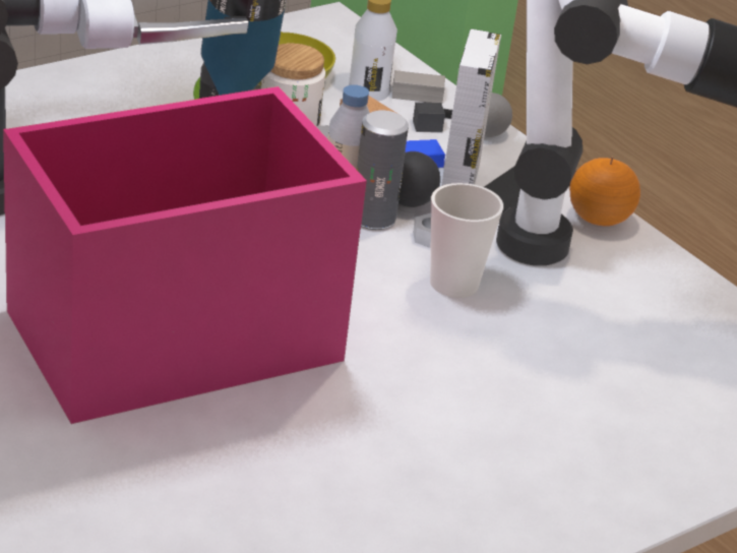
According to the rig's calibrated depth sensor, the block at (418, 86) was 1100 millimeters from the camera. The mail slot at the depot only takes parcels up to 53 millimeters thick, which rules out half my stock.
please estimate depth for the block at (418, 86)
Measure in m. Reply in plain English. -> The block at (418, 86) is at a depth of 1.1m.
